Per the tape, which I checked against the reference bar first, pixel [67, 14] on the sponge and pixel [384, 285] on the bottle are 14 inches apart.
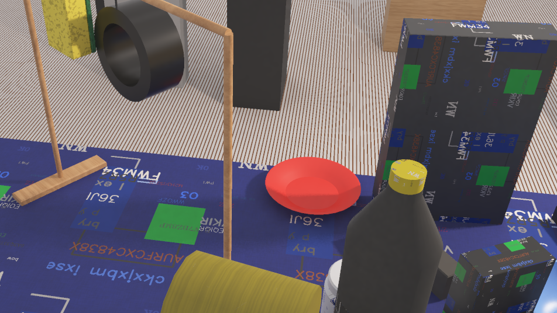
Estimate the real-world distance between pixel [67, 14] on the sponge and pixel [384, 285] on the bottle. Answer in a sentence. The direct distance between pixel [67, 14] on the sponge and pixel [384, 285] on the bottle works out to 14 inches.
